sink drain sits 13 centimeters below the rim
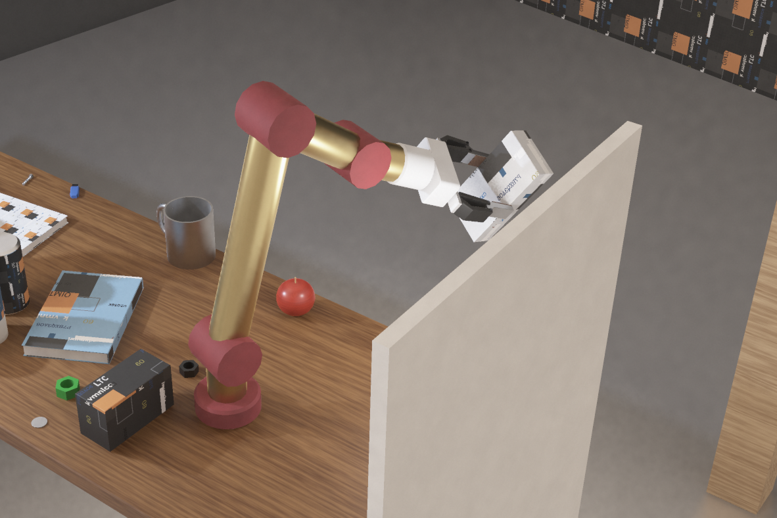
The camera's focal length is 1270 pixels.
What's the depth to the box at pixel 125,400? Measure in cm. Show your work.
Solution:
Physical span ≈ 15.6 cm
Edge pixels: (80, 431), (169, 365)
Span in the image = √((169 − 80)² + (431 − 365)²) = 111 px
Depth = focal length × physical span ÷ span in the image = 1270 × 15.6 ÷ 111 = 178.5 cm
